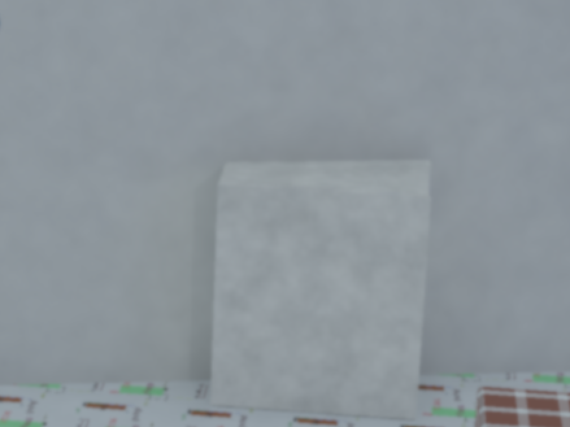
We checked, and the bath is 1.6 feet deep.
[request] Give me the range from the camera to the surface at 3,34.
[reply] 10.2 feet
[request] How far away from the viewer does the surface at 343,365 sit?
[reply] 10.5 feet
